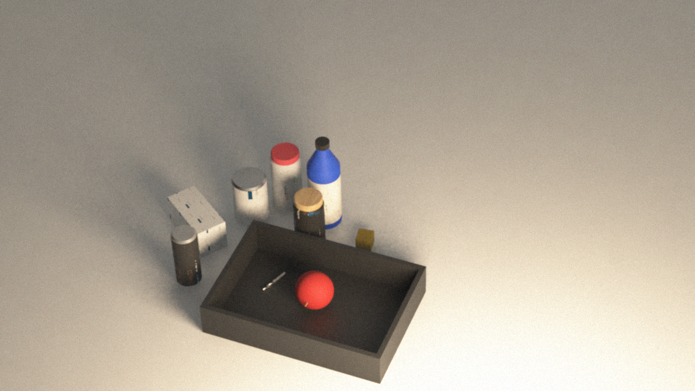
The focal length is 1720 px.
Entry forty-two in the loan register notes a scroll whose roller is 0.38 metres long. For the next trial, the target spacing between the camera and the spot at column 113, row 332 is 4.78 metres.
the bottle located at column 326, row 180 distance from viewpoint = 3.53 metres.
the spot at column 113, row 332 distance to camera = 3.44 metres.
